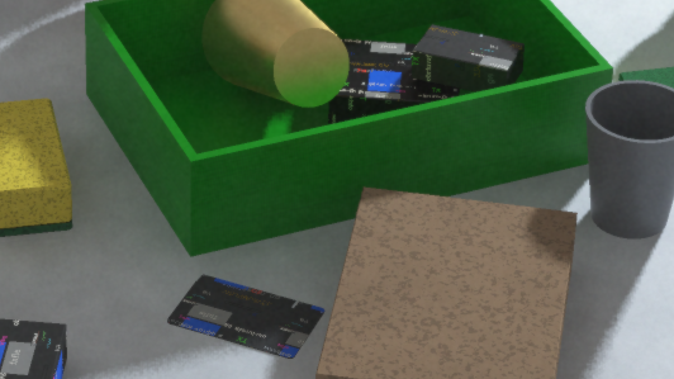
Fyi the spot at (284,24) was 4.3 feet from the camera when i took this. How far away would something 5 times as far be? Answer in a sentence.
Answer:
That would be 21.5 feet.
